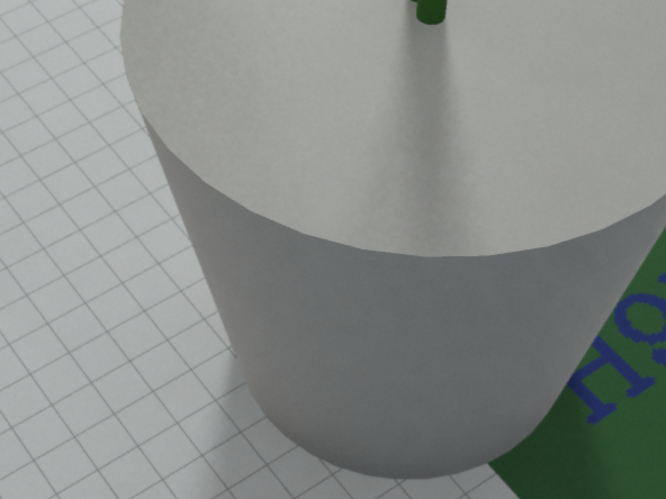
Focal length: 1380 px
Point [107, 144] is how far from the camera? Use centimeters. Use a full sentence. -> Along the camera's viewing axis, point [107, 144] is 28.9 centimetres out.
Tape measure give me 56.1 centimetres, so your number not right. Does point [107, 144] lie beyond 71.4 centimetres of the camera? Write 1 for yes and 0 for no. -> 0
